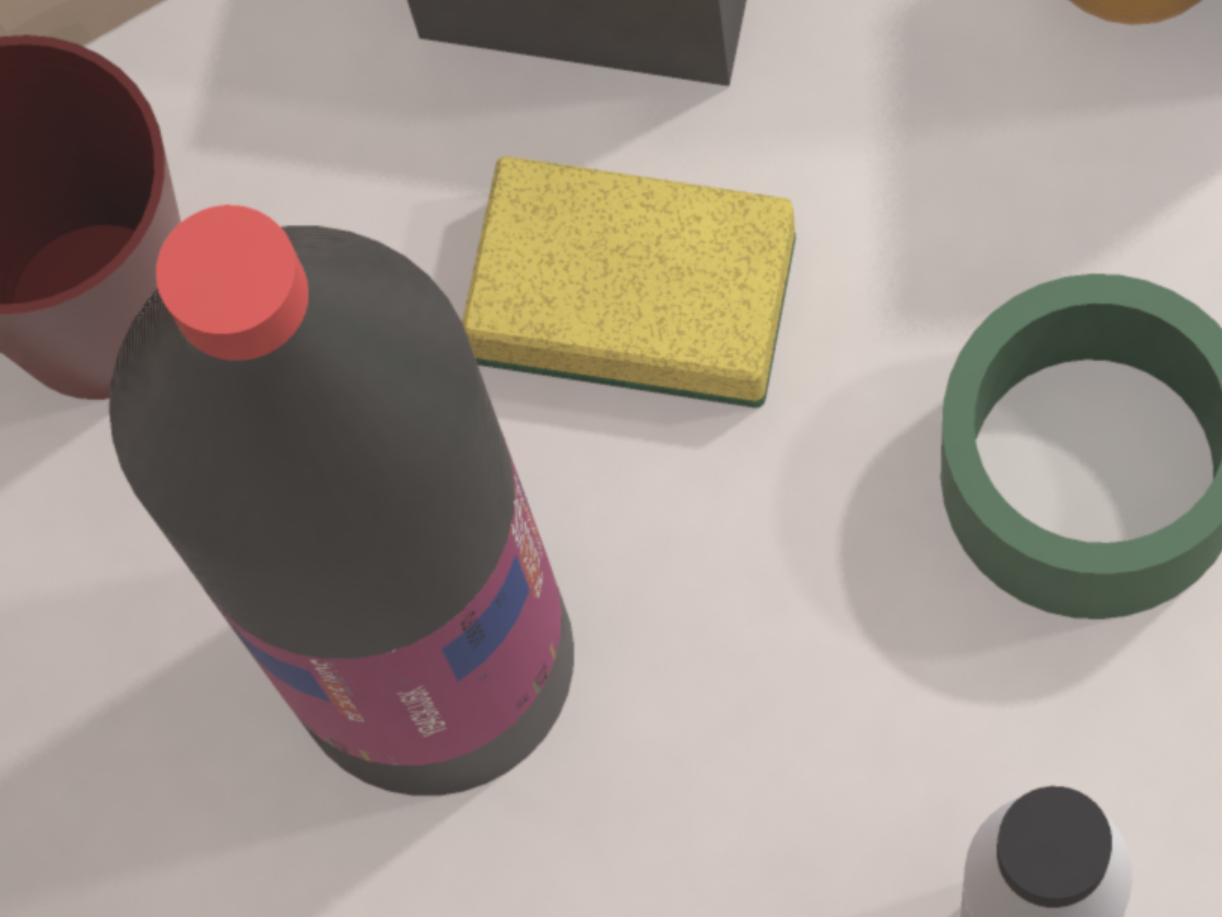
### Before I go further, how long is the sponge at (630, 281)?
~9.7 cm

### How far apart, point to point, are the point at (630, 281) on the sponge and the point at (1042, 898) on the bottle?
~26.9 cm

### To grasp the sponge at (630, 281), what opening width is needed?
~6.6 cm

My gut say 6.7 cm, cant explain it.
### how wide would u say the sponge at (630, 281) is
~6.6 cm

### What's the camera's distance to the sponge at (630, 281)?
~99.7 cm

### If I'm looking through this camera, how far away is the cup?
~101.9 cm

